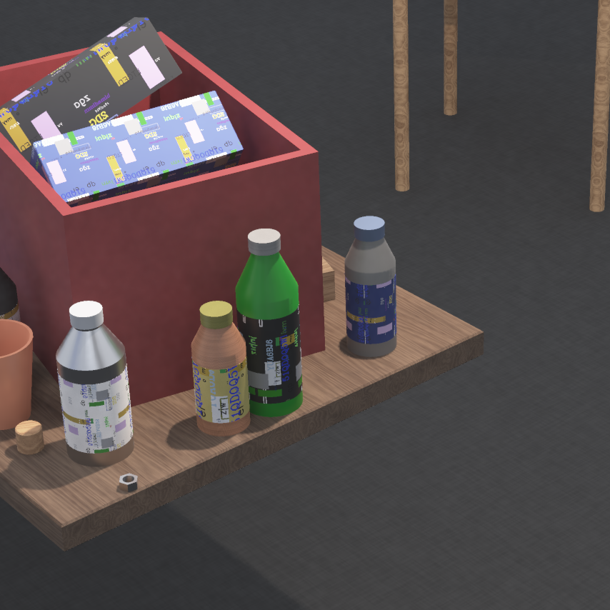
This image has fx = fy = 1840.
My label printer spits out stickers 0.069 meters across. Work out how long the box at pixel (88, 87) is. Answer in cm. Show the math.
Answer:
Distance from the camera ~ 187.7 cm
Edges: (11, 143), (162, 42)
Size in pixels = sqrt((162 - 11)**2 + (143 - 42)**2) = 182 px
True size = distance from the camera * size in pixels / focal length = 187.7 * 182 / 1840 = 18.6 cm
